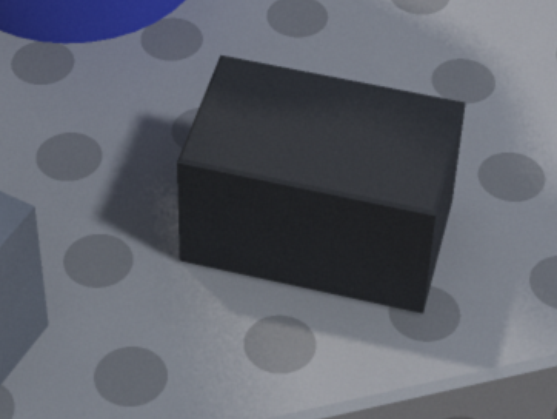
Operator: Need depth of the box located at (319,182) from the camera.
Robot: Approx. 41.7 centimetres.
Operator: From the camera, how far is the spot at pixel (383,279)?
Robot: Approx. 43.3 centimetres.
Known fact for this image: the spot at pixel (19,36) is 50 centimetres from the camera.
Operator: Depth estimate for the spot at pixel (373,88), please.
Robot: Approx. 43.7 centimetres.
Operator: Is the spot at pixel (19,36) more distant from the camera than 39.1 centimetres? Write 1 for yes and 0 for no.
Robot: 1
